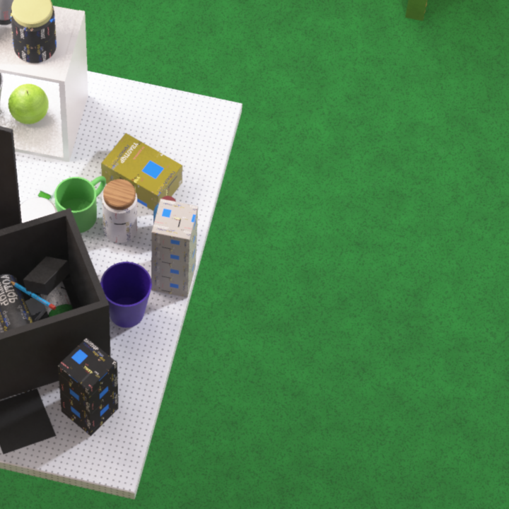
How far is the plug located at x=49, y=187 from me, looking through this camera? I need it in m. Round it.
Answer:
3.9 m or so.
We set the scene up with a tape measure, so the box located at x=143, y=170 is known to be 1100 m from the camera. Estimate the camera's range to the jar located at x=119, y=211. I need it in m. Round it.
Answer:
Depth: 3.8 m.
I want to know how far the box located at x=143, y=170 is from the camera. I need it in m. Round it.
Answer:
That 1100 m doesn't fit this picture. I'd estimate 3.9 m.
